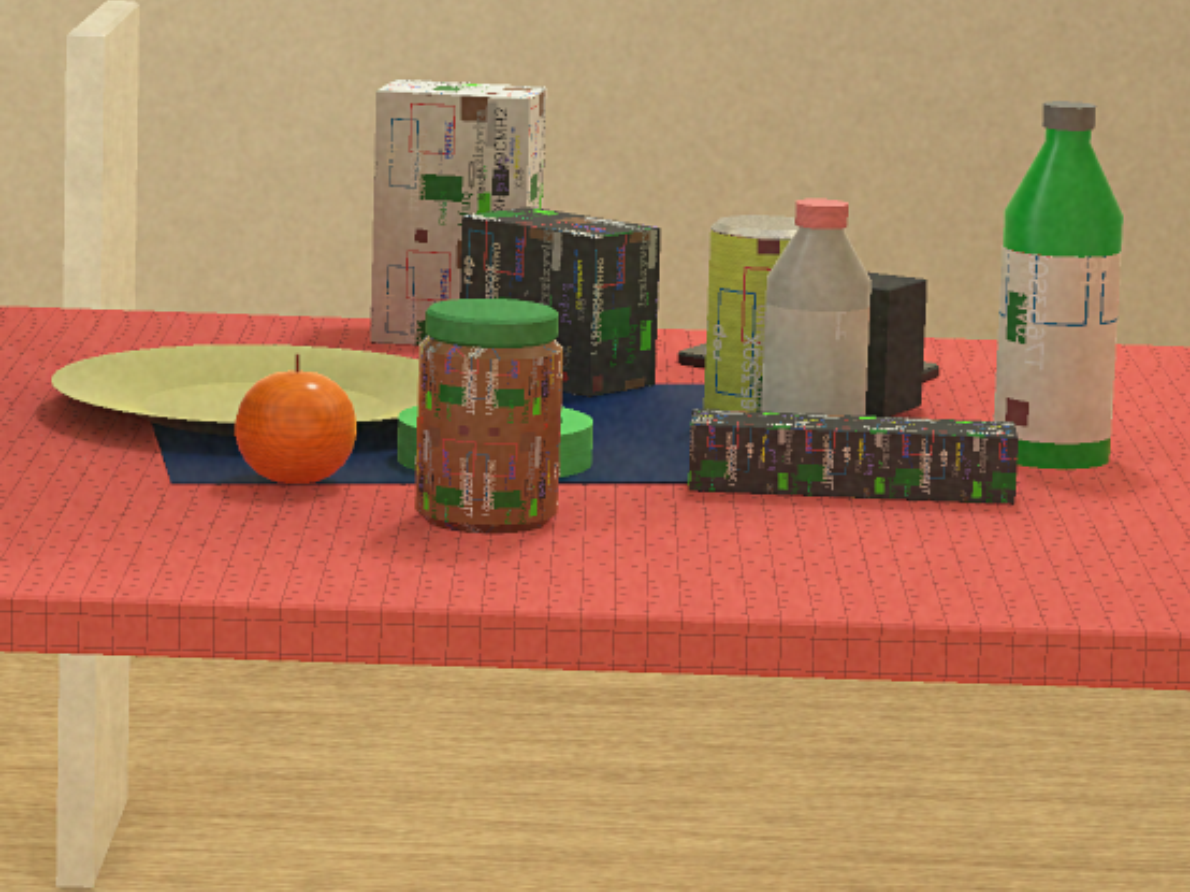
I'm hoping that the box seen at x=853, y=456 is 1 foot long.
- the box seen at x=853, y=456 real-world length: 0.6 feet
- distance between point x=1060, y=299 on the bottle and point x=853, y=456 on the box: 0.6 feet
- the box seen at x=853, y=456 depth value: 7.9 feet
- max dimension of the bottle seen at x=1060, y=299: 0.7 feet
